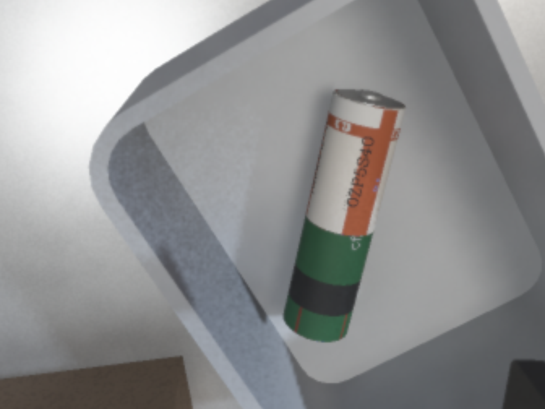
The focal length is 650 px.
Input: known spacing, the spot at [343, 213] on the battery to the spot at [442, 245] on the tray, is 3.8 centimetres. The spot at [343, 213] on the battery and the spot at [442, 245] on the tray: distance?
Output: 3.8 centimetres
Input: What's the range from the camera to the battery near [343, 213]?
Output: 15.2 centimetres
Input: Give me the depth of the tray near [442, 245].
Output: 17.5 centimetres
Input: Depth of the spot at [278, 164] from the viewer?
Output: 16.5 centimetres
